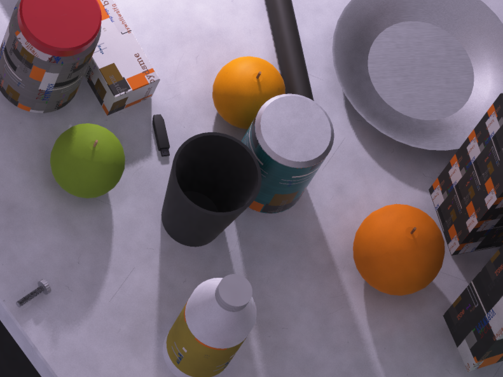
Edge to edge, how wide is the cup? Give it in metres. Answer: Around 0.08 meters, I'd say.
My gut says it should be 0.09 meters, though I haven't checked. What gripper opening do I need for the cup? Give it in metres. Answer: That'd be about 0.08 meters.
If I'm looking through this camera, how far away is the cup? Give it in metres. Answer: Depth: 2.46 meters.
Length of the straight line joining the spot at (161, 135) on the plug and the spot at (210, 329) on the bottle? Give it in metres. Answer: About 0.26 meters apart.
